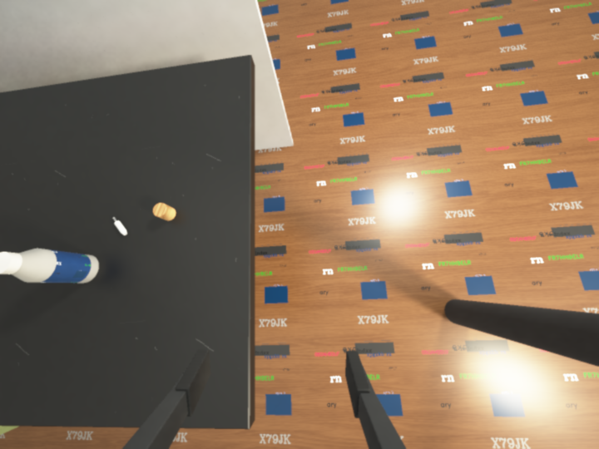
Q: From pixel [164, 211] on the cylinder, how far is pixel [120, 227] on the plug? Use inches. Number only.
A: 4.1
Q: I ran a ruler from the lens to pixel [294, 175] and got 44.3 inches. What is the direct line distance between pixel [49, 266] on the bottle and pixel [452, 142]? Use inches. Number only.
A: 52.6
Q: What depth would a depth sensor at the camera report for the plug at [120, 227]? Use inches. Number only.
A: 18
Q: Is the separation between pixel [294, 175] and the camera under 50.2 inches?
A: yes
